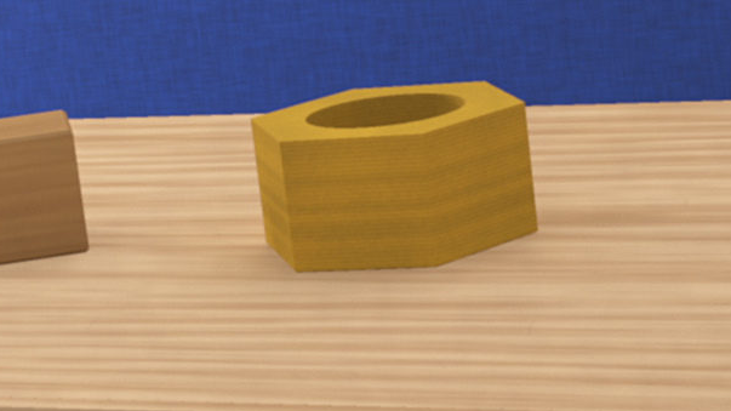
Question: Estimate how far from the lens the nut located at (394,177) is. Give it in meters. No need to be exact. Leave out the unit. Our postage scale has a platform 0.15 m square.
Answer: 0.4

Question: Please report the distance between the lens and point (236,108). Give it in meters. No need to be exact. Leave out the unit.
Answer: 1.17

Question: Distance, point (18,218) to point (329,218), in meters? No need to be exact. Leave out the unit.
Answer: 0.06

